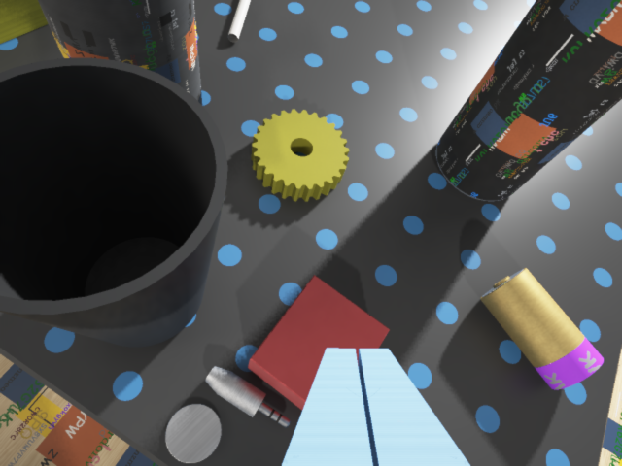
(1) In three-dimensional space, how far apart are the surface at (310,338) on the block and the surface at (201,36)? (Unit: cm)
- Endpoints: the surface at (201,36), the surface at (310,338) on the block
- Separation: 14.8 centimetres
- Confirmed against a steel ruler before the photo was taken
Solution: 14.8 centimetres.
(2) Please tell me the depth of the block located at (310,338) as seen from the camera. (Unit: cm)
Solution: About 12.4 centimetres.
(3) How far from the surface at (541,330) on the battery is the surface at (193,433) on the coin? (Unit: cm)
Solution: About 11.3 centimetres.
